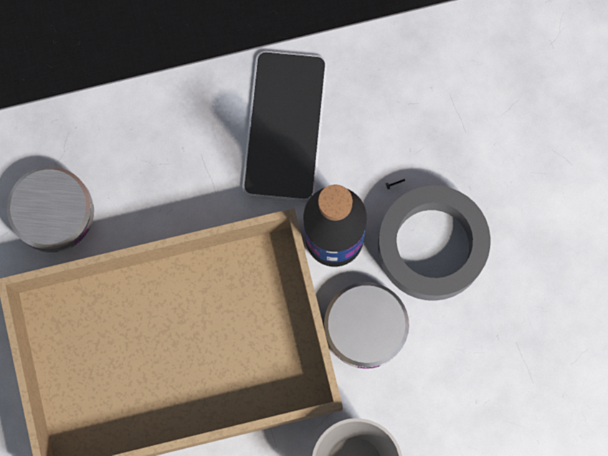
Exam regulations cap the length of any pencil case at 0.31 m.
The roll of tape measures 0.11 m across.
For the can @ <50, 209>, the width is 0.09 m.
